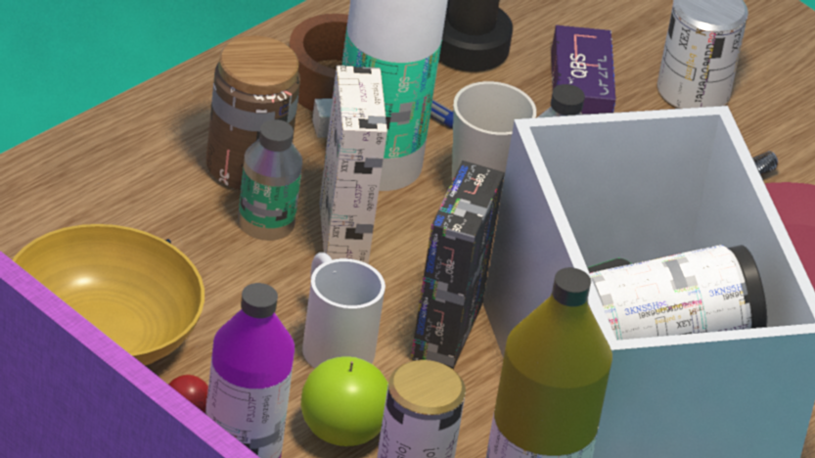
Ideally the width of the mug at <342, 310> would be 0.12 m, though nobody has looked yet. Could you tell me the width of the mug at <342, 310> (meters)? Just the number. 0.06
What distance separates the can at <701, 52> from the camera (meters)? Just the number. 3.6
